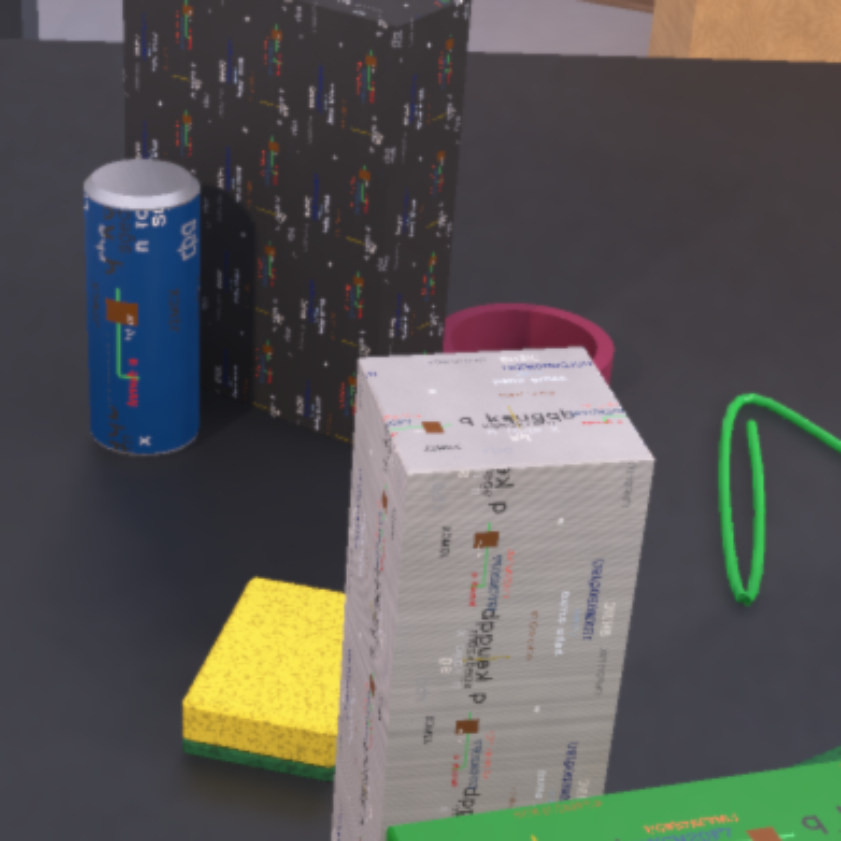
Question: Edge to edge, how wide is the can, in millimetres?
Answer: 52 millimeters

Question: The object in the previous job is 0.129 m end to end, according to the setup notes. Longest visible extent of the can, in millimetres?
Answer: 139 millimeters

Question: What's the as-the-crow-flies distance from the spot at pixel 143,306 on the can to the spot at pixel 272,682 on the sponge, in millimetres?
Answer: 230 millimeters

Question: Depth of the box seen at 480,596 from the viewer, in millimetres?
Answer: 593 millimeters

